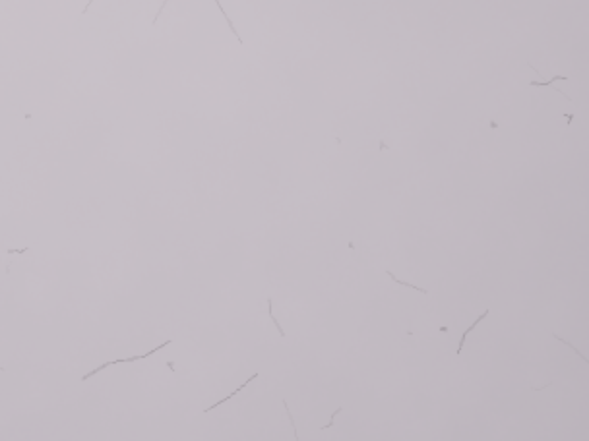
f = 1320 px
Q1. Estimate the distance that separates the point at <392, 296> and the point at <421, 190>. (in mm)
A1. Around 21 mm.

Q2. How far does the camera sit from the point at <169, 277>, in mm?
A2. Around 257 mm.

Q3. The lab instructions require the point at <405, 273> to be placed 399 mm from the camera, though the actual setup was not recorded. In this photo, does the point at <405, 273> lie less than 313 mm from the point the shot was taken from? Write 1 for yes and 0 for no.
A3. 1

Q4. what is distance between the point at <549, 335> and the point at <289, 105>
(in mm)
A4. Around 66 mm.

